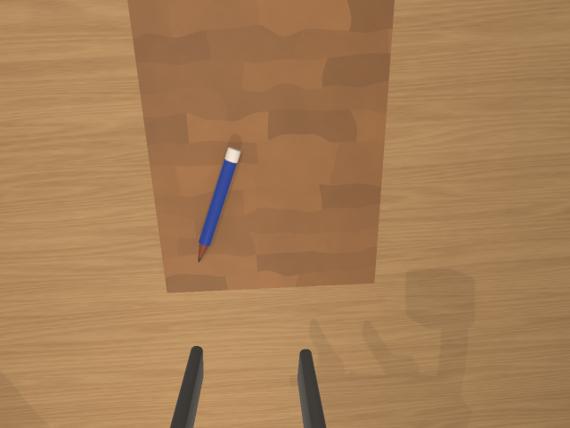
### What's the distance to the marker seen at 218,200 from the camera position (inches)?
14.6 in

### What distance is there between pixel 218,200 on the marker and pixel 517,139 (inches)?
13.6 in

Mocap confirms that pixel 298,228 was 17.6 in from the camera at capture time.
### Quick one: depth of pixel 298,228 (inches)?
17.6 in

